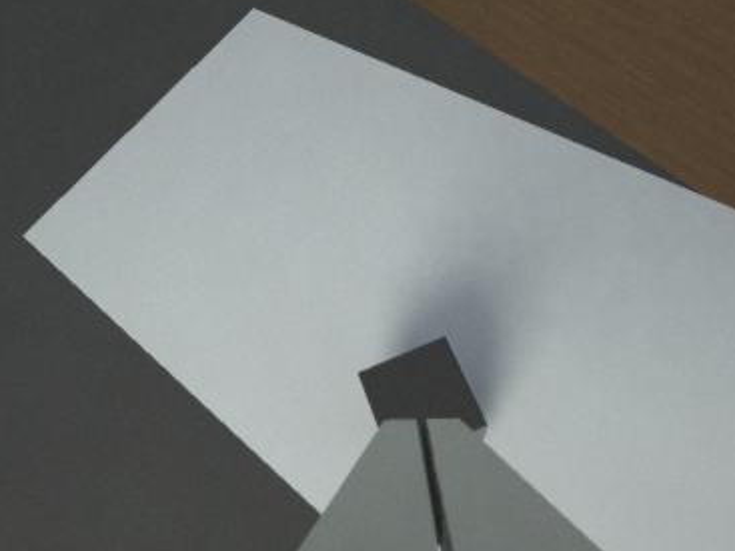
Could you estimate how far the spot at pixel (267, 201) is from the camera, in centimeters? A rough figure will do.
About 27 centimetres from the camera.

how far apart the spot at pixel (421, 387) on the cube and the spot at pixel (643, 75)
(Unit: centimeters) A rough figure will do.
roughly 156 centimetres

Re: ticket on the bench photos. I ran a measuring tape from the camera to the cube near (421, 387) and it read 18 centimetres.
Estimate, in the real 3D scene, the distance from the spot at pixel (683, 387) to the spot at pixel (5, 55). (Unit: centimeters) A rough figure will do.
Straight line: 52 centimetres.

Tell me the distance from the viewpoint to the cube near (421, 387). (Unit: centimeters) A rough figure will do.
It's 18 centimetres away.

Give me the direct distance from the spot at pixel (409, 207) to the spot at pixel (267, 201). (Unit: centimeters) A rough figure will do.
8 centimetres

